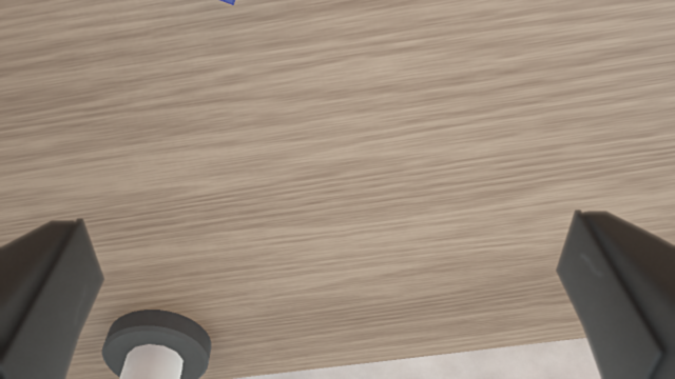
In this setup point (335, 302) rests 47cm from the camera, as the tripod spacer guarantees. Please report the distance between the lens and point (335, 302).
47cm.
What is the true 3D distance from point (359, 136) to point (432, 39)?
7.9cm.
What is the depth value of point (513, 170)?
38.8cm.
